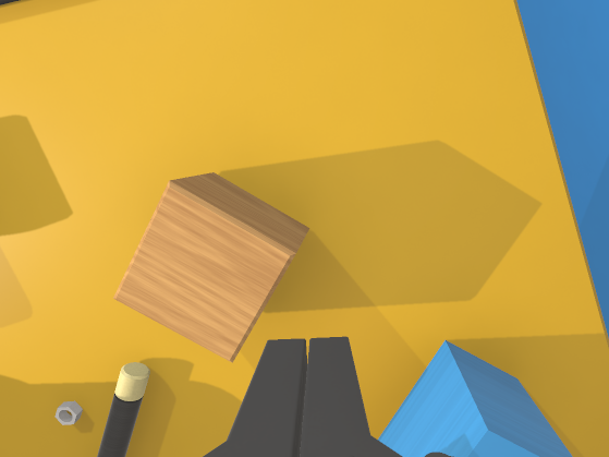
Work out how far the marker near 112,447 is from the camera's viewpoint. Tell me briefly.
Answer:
198 millimeters.
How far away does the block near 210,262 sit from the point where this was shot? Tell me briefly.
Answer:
That's 138 millimeters.
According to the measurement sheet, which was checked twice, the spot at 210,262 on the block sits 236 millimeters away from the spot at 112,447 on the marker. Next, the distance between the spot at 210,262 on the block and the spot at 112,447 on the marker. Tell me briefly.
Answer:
I get 236 millimeters.
